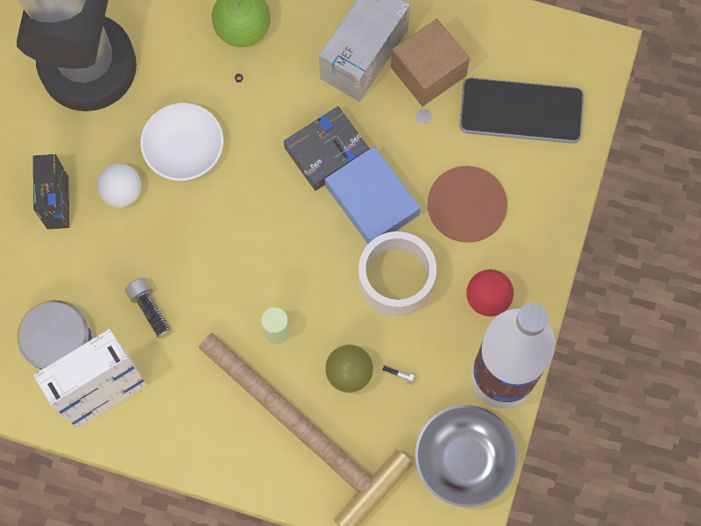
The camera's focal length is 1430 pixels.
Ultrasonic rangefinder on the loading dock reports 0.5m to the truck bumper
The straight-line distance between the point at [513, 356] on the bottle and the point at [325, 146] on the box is 0.4m.
